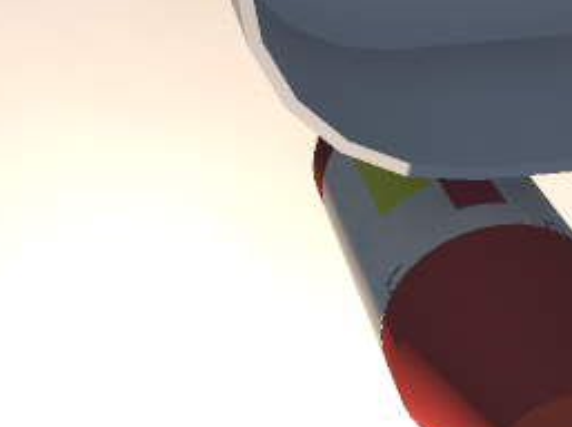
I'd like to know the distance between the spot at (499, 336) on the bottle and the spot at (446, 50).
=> 108 millimeters
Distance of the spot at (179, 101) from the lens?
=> 311 millimeters
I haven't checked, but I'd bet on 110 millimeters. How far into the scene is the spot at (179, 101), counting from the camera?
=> 311 millimeters
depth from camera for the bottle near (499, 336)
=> 227 millimeters
